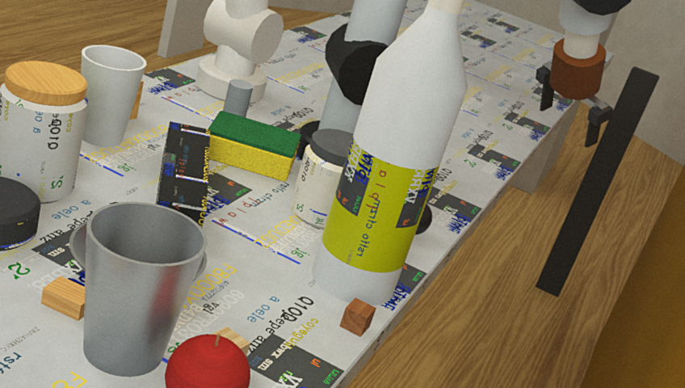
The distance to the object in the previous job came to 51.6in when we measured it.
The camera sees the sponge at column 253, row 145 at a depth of 41.5in.
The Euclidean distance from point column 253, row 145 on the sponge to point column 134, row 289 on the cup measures 17.1in.
